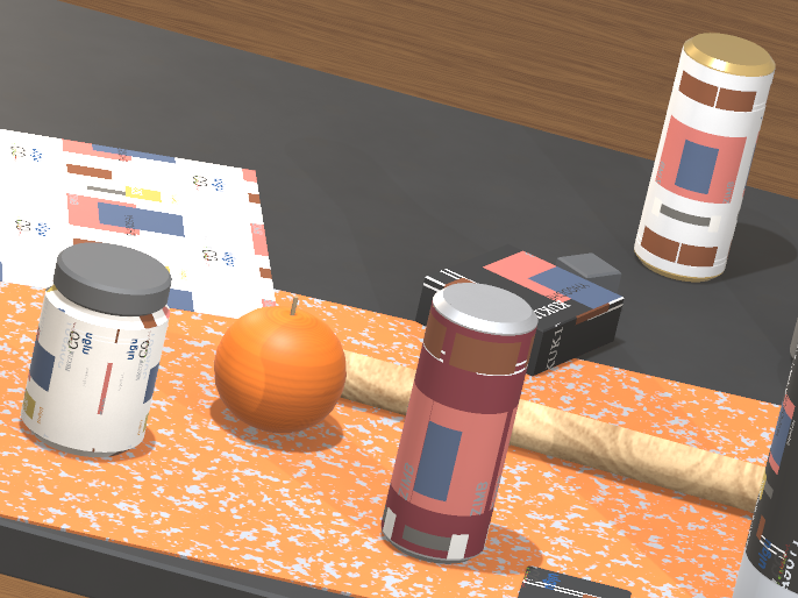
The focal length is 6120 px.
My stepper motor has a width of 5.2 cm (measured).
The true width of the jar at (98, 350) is 6 cm.
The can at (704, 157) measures 5 cm across.
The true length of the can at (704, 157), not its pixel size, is 14 cm.
